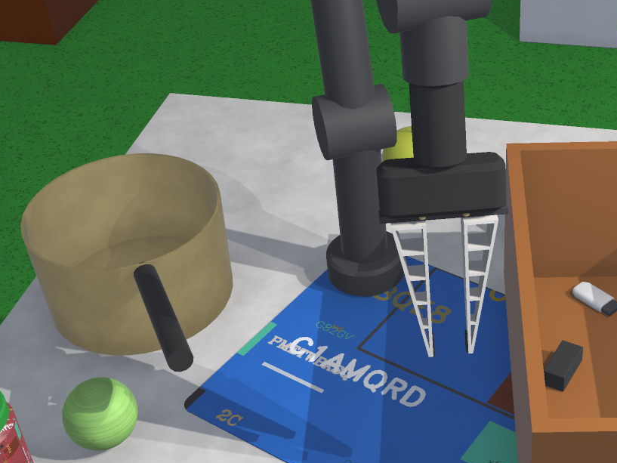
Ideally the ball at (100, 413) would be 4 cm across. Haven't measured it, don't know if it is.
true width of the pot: 19 cm
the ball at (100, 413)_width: 6 cm
